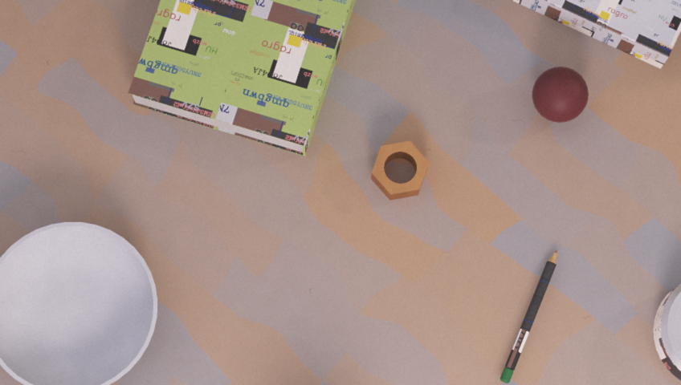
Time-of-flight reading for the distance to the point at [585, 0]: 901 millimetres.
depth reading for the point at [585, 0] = 901 millimetres
